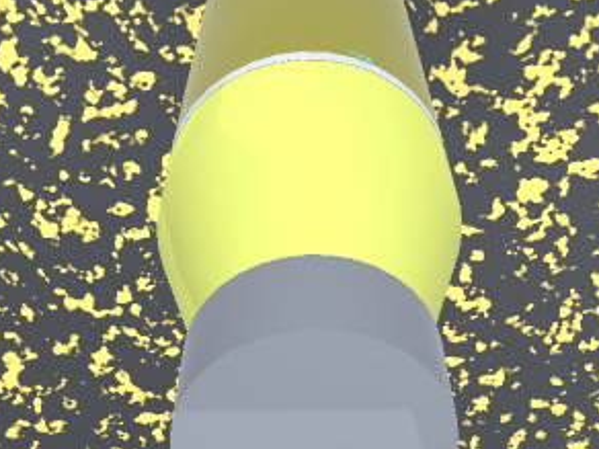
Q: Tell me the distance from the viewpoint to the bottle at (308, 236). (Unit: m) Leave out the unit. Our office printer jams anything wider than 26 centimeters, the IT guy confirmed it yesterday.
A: 0.116
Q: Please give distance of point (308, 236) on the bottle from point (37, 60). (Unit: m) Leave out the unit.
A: 0.129
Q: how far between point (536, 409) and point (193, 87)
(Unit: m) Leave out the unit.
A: 0.163
